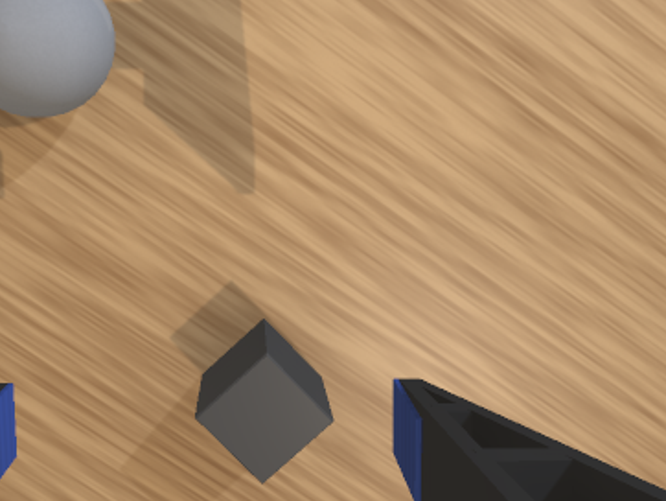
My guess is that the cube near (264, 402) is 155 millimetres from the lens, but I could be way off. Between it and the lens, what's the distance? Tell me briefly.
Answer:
The camera depth at the cube near (264, 402) is 168 millimetres.
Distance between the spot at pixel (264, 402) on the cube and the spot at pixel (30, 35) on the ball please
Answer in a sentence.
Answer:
The distance from the spot at pixel (264, 402) on the cube to the spot at pixel (30, 35) on the ball is 116 millimetres.
